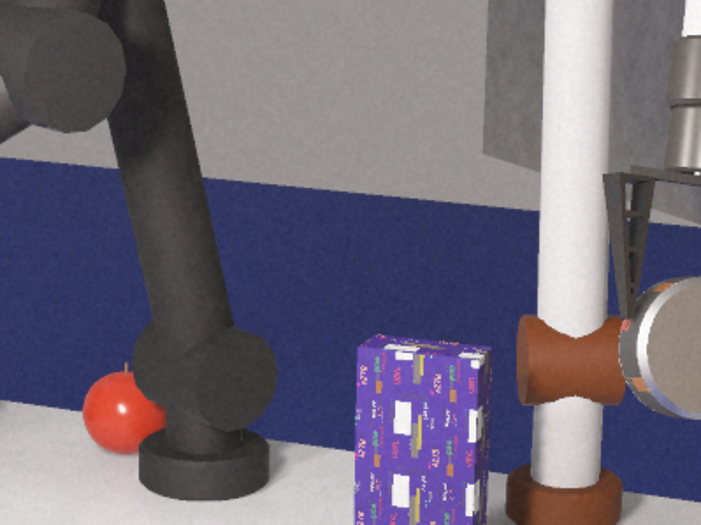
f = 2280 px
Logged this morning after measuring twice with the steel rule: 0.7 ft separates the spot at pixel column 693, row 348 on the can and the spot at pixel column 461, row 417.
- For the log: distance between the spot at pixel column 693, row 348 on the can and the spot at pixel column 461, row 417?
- 0.7 ft, going by the figure you gave.
